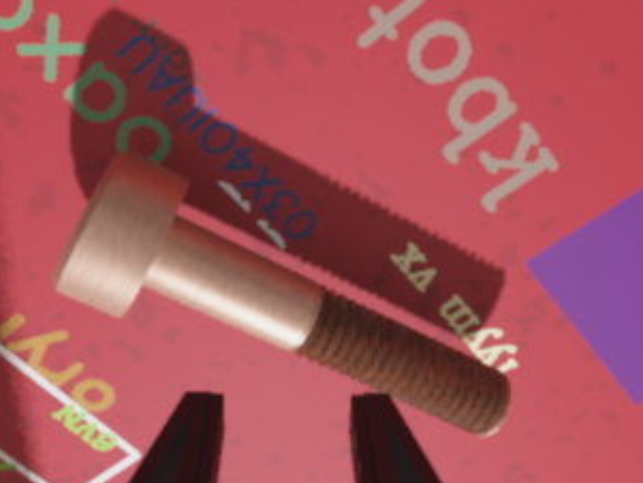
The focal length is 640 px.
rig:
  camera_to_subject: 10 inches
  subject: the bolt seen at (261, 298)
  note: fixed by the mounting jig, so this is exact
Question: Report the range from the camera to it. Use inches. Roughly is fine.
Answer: 10

